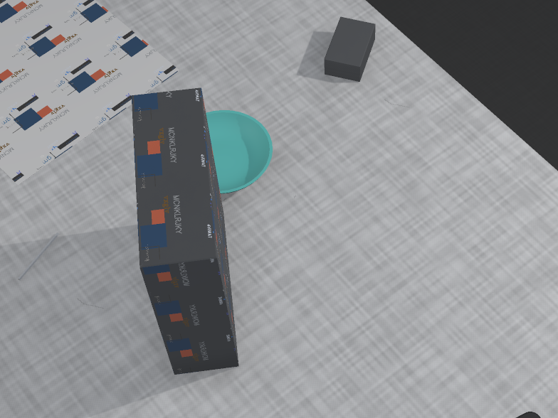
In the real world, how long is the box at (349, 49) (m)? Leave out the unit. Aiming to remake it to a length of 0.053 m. 0.066
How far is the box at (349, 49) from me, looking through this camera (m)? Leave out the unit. 1.14
